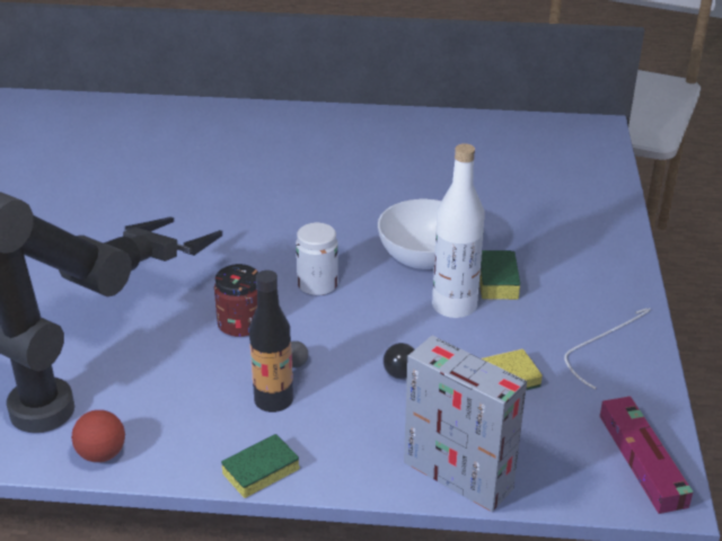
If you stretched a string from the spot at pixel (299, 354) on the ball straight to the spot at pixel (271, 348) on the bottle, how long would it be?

Close to 0.4 feet.

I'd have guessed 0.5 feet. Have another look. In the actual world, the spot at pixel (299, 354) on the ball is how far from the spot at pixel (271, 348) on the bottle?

Roughly 0.4 feet in a straight line.

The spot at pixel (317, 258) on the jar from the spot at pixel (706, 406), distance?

The distance is about 3.9 feet.

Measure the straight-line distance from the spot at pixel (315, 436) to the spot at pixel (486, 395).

Approximately 1.1 feet.

